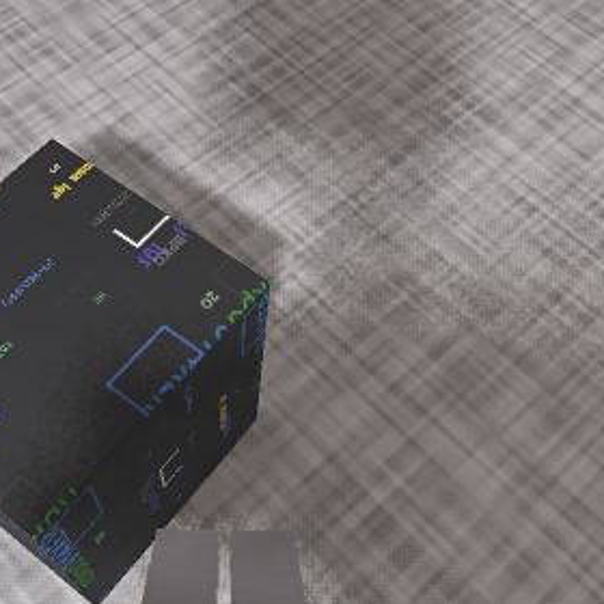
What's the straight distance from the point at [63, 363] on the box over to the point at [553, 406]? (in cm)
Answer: around 20.5 centimetres
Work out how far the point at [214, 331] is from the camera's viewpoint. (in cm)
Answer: around 20.5 centimetres
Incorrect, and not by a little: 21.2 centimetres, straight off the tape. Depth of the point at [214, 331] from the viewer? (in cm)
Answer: 21.2 centimetres
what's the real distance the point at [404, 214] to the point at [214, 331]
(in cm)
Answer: around 18.3 centimetres
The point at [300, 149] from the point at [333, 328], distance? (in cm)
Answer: around 10.3 centimetres
